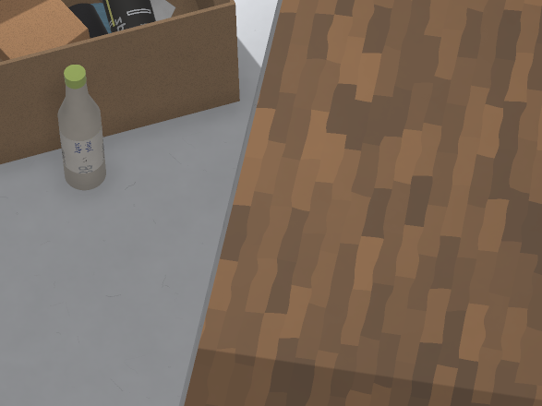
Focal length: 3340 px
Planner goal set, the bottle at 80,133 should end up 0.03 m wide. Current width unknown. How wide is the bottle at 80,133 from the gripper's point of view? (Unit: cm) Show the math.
Depth ≈ 466.6 cm
Edge pixels: (59, 129), (101, 125)
Size in the image = √((101 - 59)² + (129 - 125)²) = 42 px
Actual size = depth × size in the image / focal length = 466.6 × 42 / 3340 = 5.9 cm
